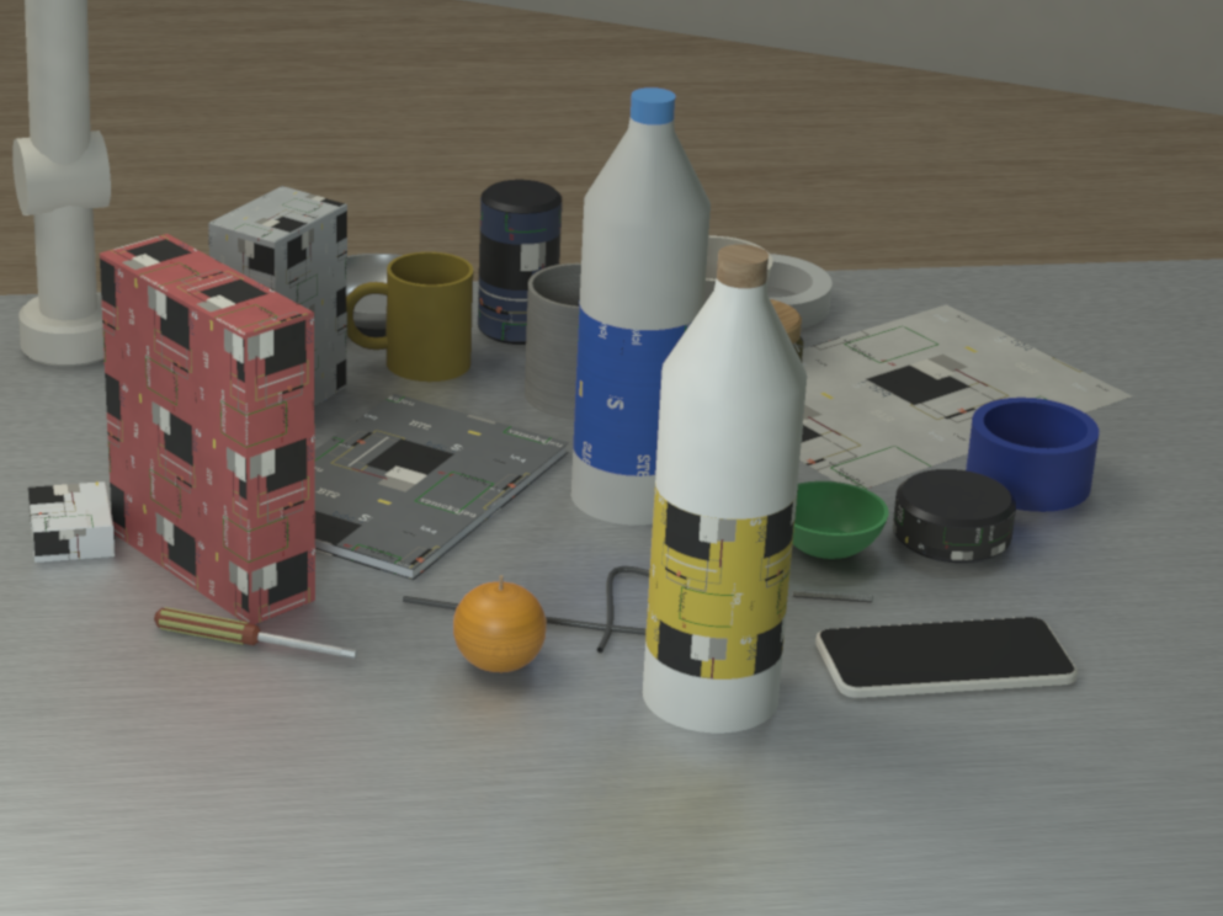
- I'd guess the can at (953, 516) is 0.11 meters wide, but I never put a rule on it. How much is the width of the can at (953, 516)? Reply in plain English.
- The true width of the can at (953, 516) is 0.08 meters.
